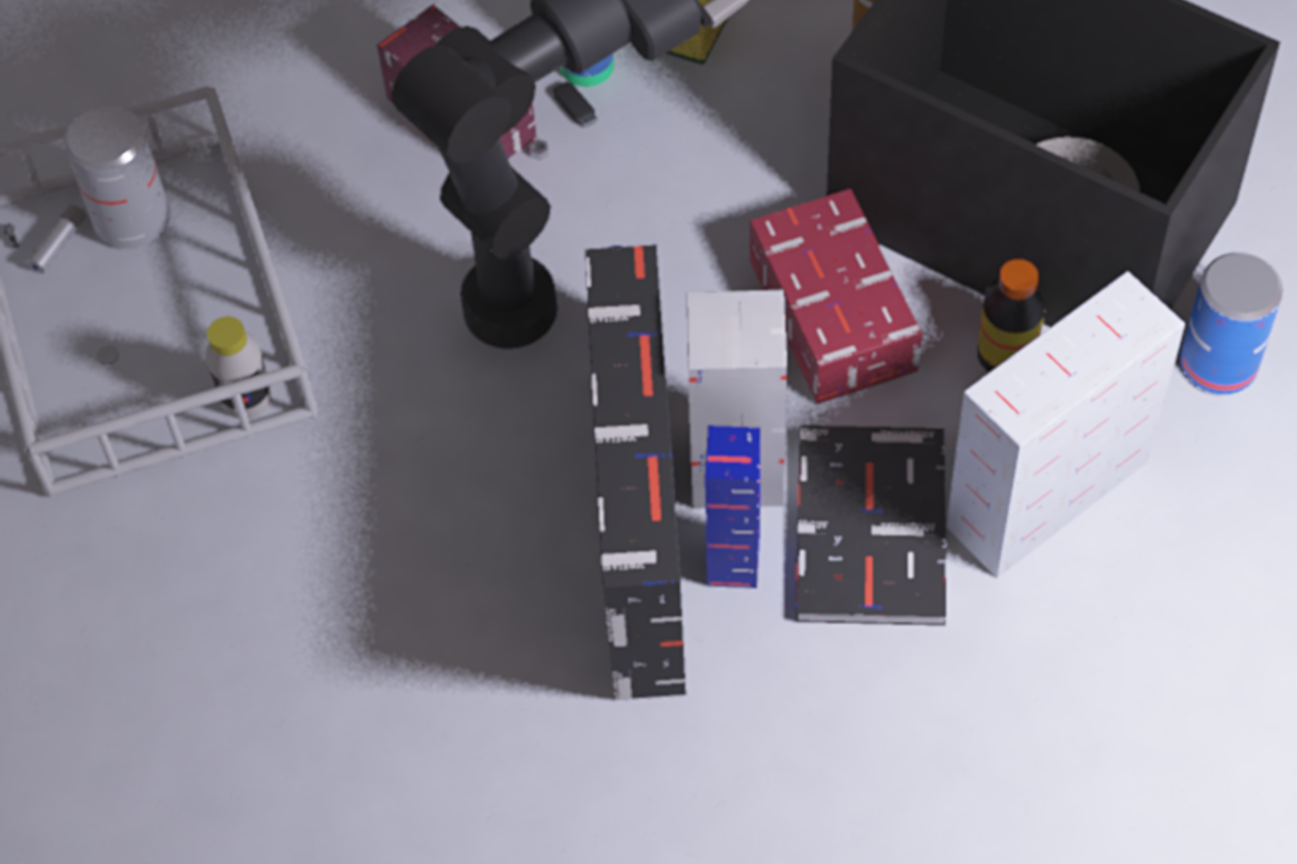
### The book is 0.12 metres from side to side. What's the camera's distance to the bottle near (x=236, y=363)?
Depth: 2.14 metres.

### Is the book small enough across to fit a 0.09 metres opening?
no

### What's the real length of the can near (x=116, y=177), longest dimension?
0.13 metres.

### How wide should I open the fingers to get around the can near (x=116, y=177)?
0.07 metres wide.

